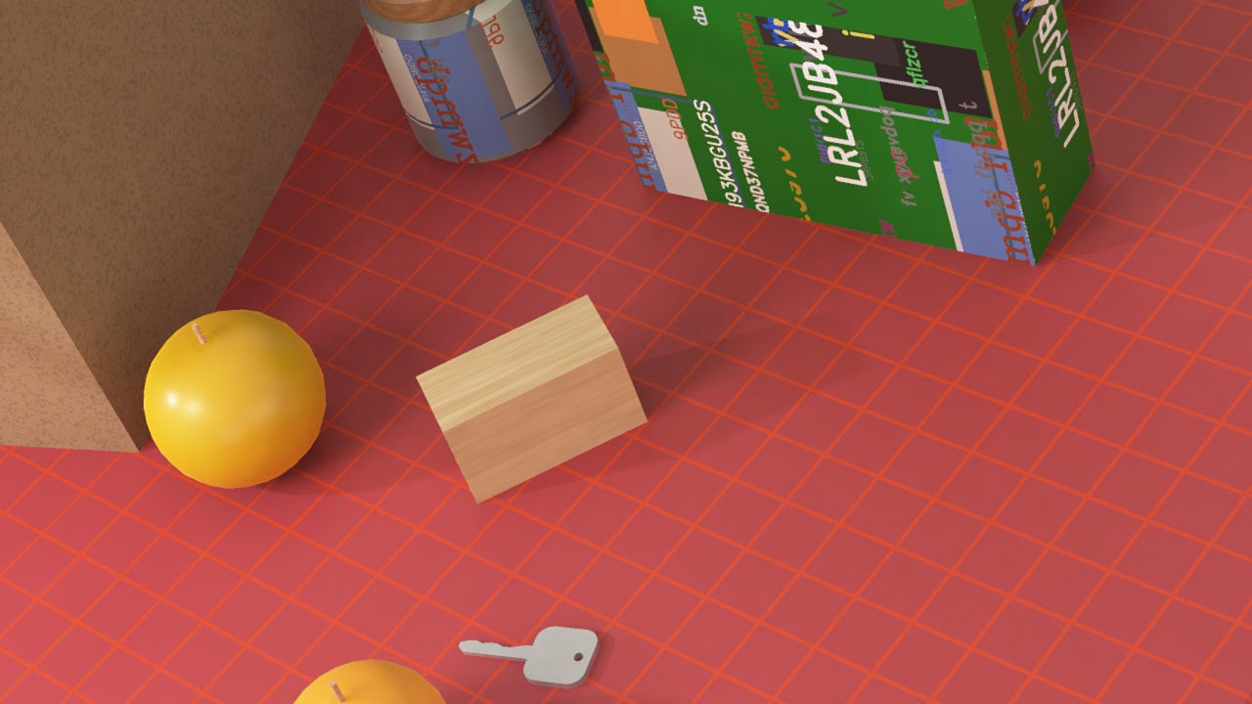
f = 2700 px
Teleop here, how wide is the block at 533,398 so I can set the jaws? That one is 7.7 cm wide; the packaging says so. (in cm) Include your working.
Real size ≈ 7.7 cm, as given
No estimate is needed, so the answer is 7.7 cm.
